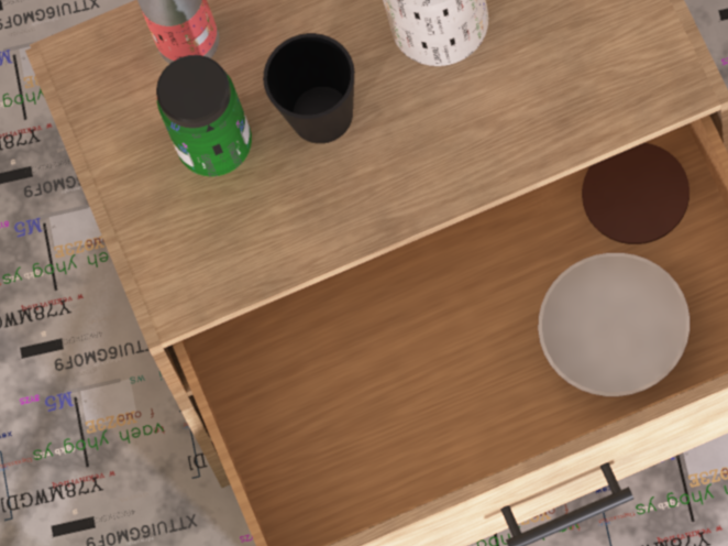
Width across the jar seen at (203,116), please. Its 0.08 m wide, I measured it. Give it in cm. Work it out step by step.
Actual span ≈ 8.0 cm (as stated)
So the width is 8.0 cm.
